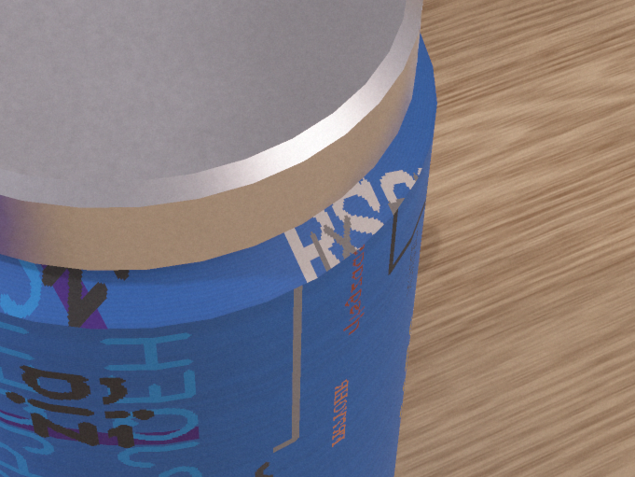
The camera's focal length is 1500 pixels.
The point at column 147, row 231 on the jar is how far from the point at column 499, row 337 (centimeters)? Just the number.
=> 17.4
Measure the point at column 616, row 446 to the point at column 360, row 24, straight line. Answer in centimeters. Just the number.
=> 15.9
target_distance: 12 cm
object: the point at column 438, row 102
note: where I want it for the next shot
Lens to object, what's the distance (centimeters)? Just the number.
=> 37.9
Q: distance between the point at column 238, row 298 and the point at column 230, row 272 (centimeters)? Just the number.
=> 0.3
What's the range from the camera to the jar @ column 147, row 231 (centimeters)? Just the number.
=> 17
